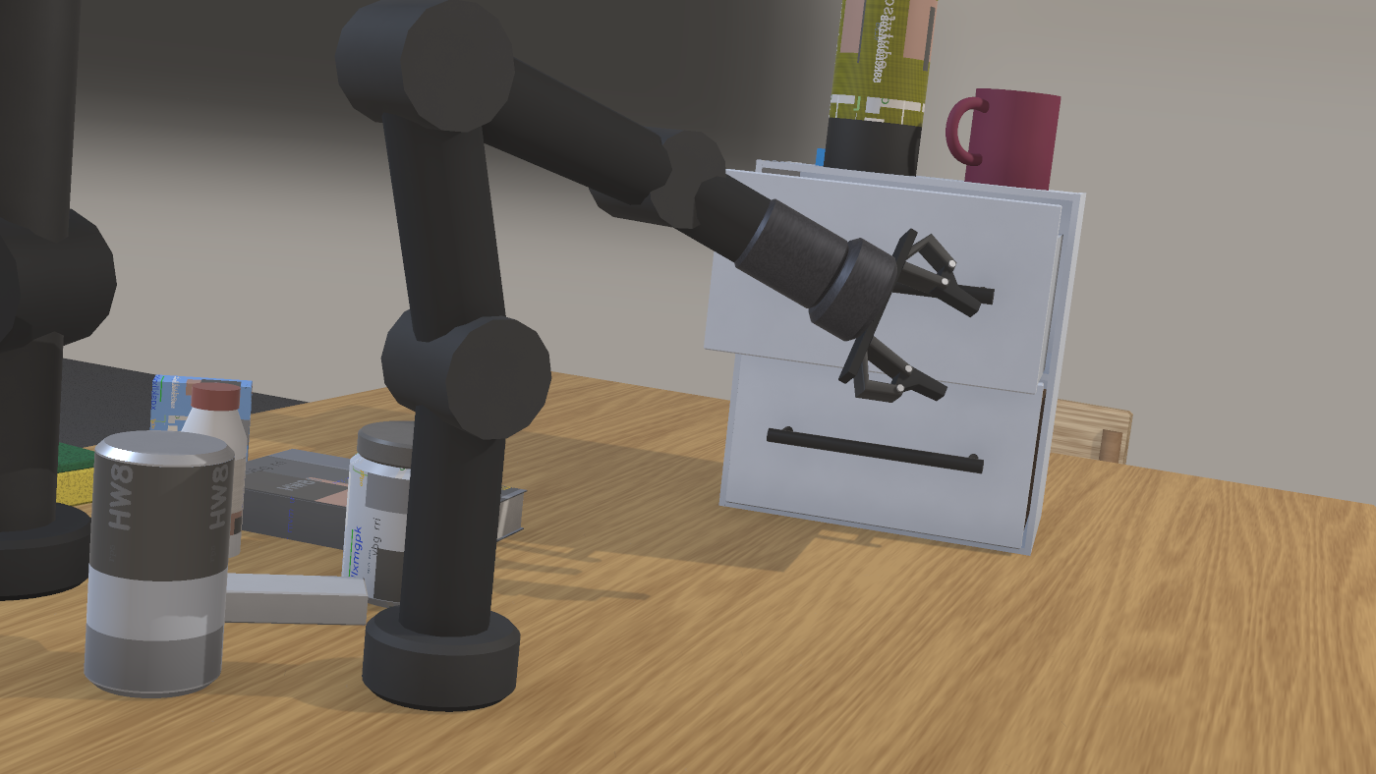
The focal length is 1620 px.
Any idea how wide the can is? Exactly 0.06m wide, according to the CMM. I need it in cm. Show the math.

Actual size = 6.0 cm (from the question)
So the width is 6.0 cm.
